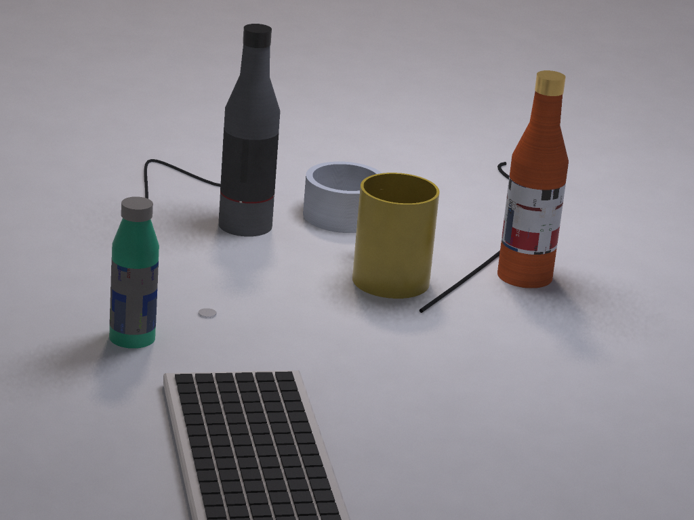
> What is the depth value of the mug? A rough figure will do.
In camera coordinates, the mug has a depth of 2 m.
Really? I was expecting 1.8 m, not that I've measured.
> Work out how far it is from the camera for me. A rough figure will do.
In camera coordinates, the mug has a depth of 2 m.
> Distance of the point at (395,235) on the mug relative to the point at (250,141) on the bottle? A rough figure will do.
Straight-line distance, the point at (250,141) on the bottle to the point at (395,235) on the mug: 0.2 m.
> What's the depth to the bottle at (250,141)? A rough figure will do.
The bottle at (250,141) is at a depth of 2.1 m.
